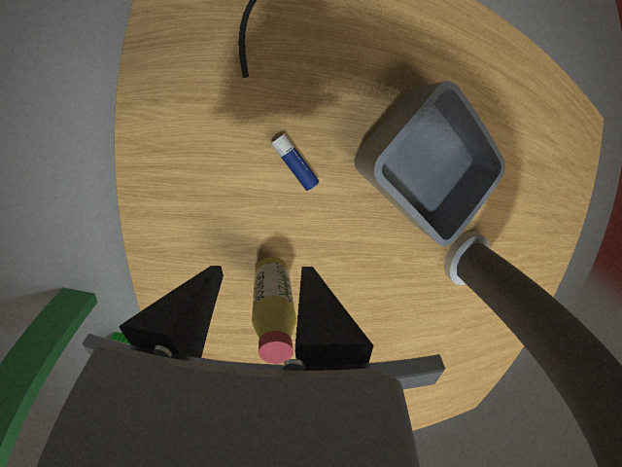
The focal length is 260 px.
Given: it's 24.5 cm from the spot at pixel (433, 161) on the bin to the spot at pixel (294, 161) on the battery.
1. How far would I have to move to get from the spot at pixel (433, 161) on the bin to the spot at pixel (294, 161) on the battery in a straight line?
24.5 cm
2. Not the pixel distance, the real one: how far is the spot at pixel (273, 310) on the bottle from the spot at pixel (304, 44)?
37.6 cm
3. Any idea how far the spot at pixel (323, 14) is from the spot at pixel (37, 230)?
257.3 cm
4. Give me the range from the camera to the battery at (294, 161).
35.3 cm
